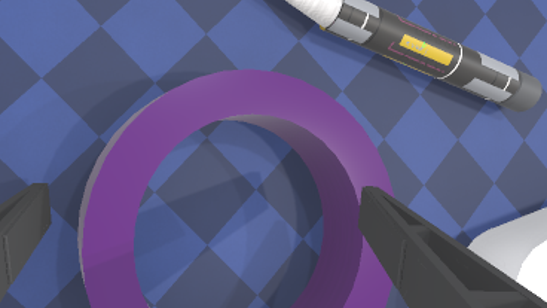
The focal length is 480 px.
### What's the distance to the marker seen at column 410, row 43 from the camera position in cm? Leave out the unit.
18.7

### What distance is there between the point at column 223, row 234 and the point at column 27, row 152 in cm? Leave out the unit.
7.2

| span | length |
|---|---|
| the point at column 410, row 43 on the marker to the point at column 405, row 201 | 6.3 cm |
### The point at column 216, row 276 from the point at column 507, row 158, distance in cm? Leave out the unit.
14.2

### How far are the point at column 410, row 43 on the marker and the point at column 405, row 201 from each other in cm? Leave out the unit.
6.3

